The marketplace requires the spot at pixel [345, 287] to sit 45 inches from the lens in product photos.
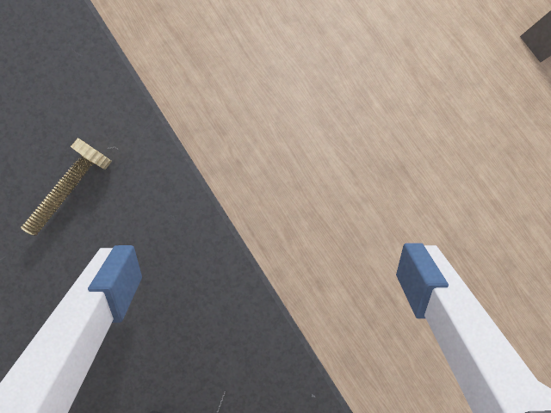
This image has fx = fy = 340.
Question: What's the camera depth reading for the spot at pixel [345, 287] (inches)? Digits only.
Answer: 41.8

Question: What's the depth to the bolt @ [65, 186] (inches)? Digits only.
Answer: 5

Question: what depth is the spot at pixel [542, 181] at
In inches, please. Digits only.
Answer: 45.1

